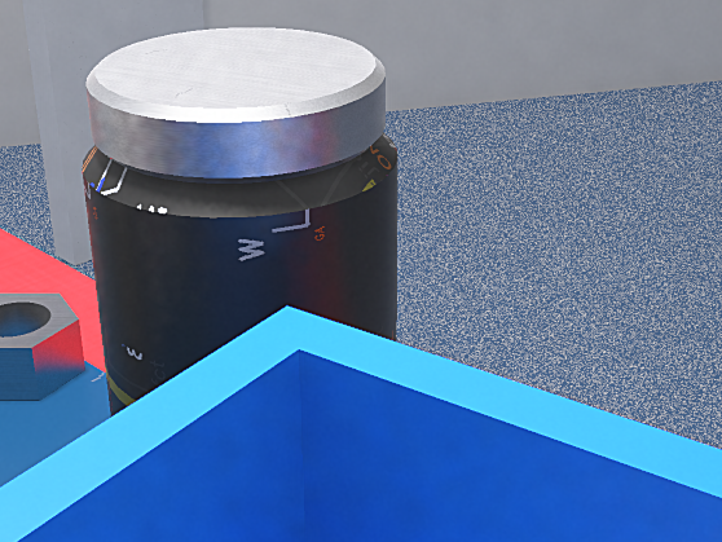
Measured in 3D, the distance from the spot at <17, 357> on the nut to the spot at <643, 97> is 340 centimetres.
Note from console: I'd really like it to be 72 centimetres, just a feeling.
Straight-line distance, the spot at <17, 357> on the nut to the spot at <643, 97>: 340 centimetres.
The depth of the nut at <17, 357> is 33 centimetres.
